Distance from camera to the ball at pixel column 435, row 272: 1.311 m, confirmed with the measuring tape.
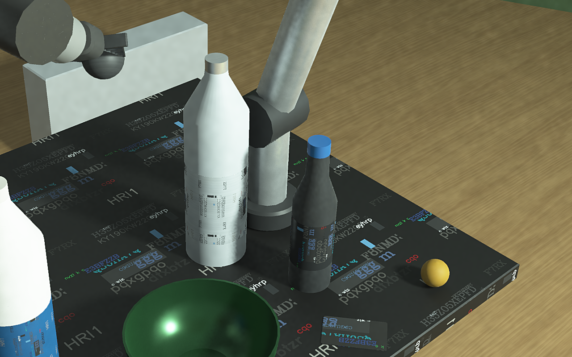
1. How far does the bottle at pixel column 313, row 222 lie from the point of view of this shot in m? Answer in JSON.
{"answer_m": 1.244}
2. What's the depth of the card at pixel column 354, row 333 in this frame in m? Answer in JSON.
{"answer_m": 1.25}
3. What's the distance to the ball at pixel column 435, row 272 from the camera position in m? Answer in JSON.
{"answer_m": 1.311}
